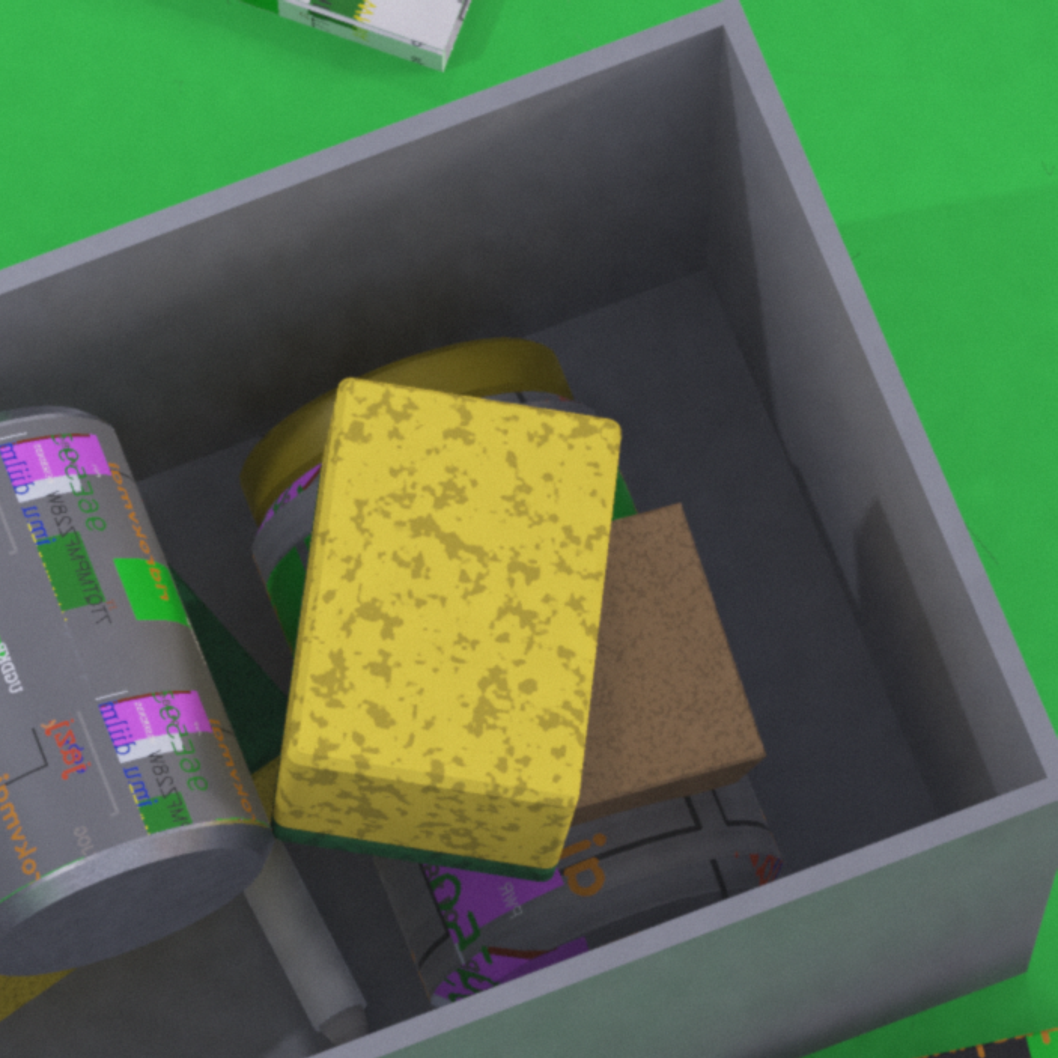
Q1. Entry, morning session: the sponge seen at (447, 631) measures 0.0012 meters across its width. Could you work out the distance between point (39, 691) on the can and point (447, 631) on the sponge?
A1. 0.09 meters

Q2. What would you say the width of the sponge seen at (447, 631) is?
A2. Roughly 0.07 meters. The 0.0012 meters figure must have the wrong number or unit.

